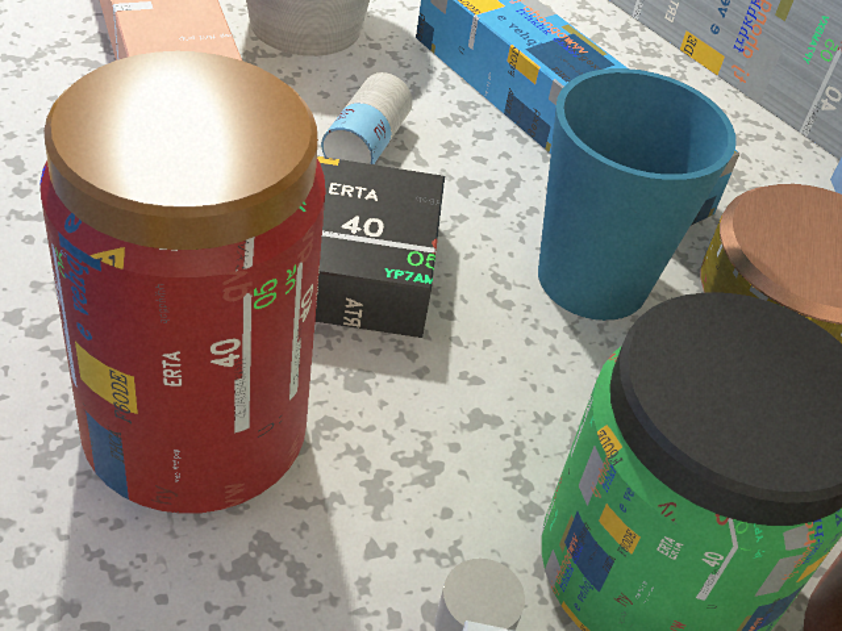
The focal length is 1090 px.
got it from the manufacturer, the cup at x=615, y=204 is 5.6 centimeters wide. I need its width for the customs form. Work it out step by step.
Actual size = 5.6 cm (from the question)
So the width is 5.6 cm.
